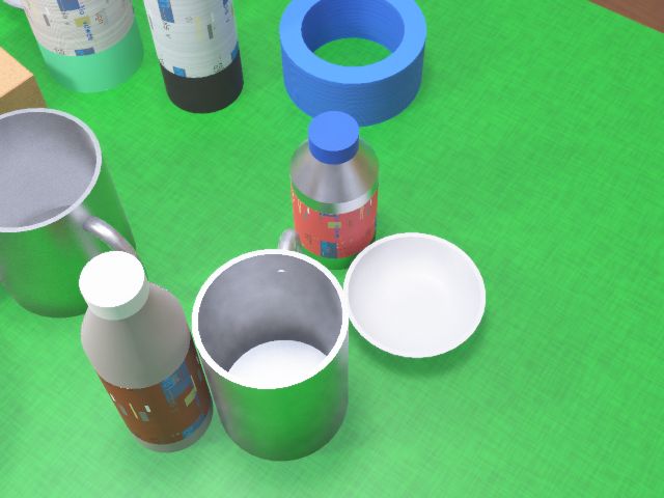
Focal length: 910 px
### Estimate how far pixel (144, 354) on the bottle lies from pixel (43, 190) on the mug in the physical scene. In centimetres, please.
22.2 cm.

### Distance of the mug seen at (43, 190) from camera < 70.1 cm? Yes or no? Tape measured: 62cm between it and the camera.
Yes.

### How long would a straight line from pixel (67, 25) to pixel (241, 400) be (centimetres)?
32.1 cm.

